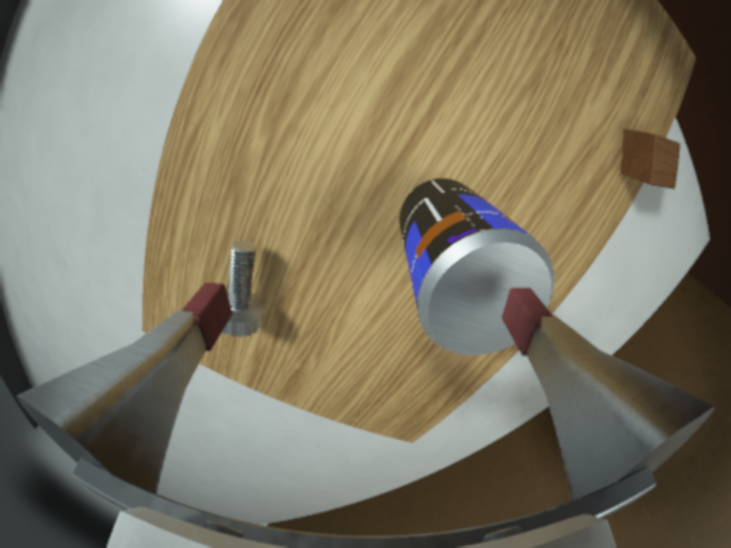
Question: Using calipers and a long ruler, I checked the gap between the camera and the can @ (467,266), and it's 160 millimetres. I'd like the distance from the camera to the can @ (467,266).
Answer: 160 millimetres.

